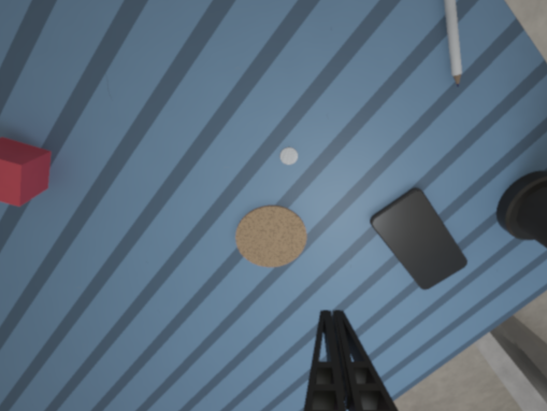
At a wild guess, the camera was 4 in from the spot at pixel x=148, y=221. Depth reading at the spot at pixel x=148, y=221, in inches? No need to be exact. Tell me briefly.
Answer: Seen from the camera, the spot at pixel x=148, y=221 lies at a depth of 15 in.
